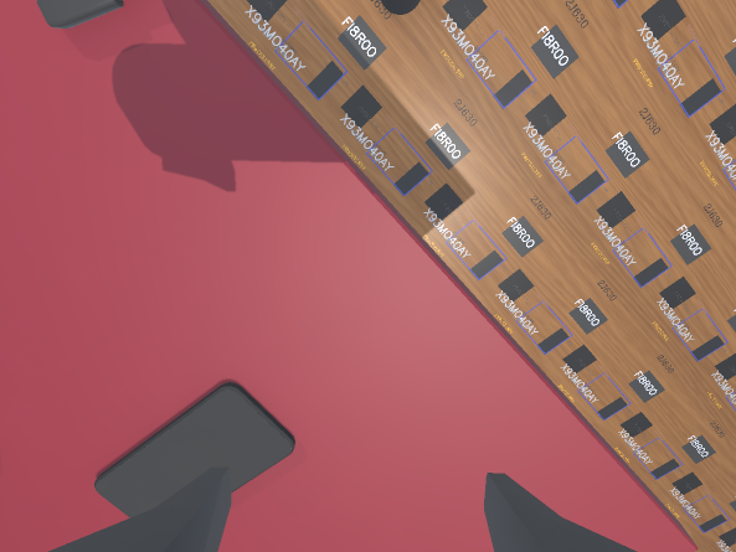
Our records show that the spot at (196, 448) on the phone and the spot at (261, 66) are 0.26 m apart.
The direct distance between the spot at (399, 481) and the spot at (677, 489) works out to 1.401 m.
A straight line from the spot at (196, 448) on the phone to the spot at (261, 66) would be 0.26 m long.
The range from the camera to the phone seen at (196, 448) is 0.332 m.
